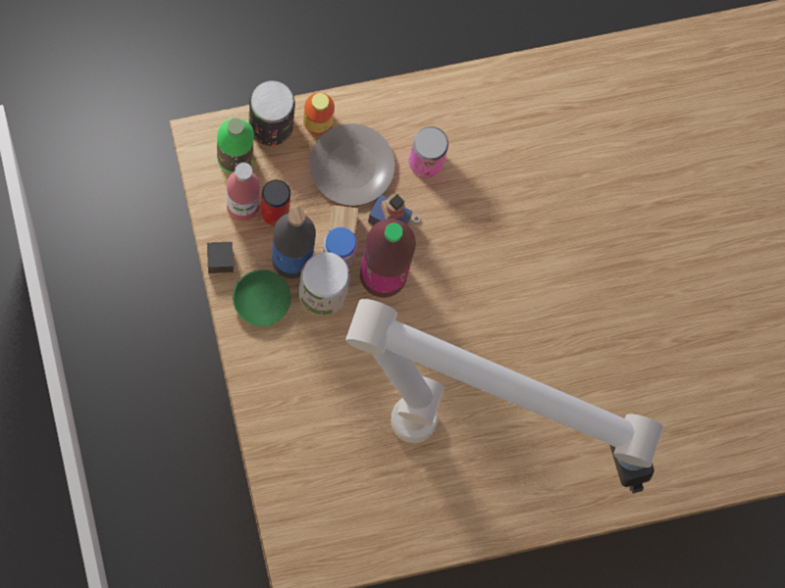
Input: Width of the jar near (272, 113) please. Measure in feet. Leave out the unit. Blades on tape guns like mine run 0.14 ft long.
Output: 0.3
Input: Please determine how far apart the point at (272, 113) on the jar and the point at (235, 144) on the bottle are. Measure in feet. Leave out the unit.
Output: 0.3
